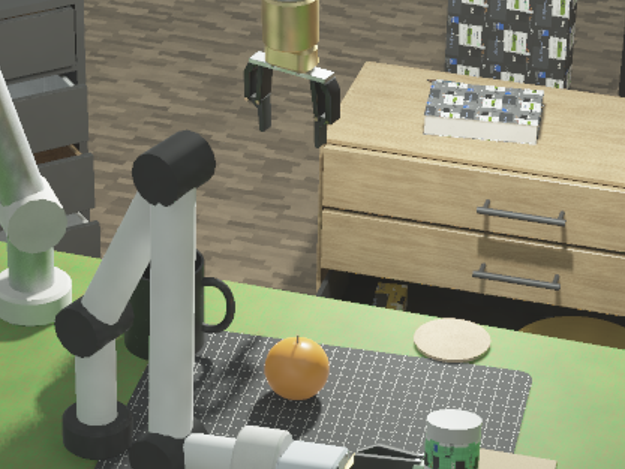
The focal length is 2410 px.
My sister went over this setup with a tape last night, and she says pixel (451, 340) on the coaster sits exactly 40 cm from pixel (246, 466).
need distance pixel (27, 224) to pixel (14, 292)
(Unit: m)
0.08
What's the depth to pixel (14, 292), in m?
2.23
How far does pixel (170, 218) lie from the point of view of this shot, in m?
1.88
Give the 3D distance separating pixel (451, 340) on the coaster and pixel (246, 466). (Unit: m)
0.4
